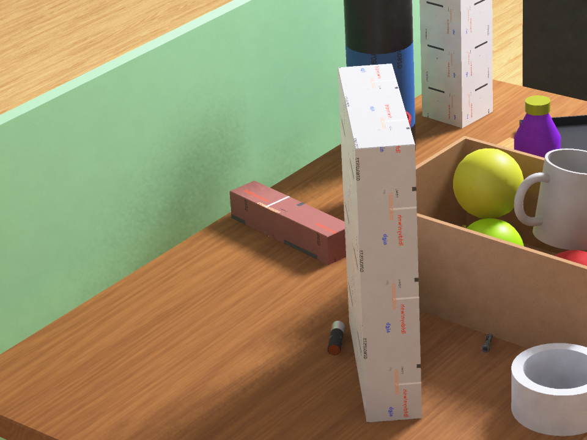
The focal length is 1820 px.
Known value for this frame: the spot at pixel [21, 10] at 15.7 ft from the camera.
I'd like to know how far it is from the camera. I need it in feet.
15.7 ft.
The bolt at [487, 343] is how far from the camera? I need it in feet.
~5.6 ft.
